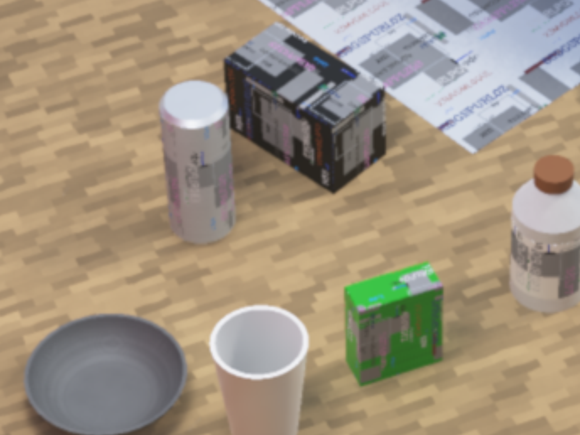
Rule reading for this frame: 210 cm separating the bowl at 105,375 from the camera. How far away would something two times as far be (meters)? That would be 4.2 m.
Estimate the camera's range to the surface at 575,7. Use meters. It's 2.39 m away.
